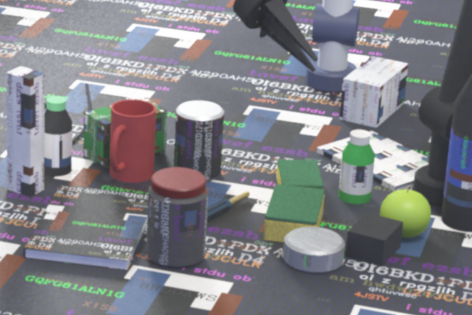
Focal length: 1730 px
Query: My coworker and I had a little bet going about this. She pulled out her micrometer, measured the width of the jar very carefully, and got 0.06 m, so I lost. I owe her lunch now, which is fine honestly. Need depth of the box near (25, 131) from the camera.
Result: 1.88 m.
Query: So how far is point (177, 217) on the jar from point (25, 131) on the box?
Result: 0.23 m.
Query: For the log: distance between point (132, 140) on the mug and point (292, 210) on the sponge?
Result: 0.21 m.
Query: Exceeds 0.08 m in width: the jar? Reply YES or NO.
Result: NO.
